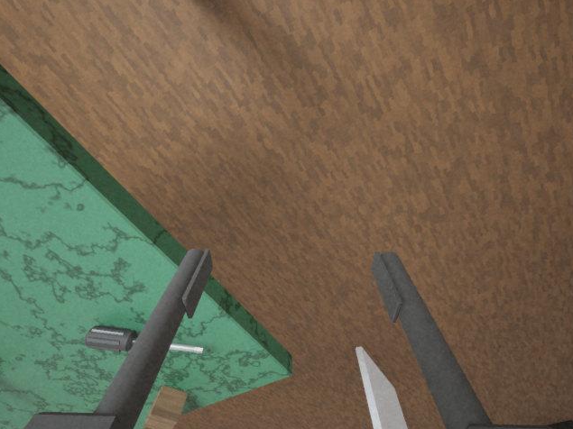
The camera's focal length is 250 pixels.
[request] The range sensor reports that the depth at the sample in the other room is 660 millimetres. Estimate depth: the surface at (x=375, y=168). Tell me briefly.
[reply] Roughly 931 millimetres.
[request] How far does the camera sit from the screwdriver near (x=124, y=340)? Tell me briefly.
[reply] 284 millimetres from the camera.
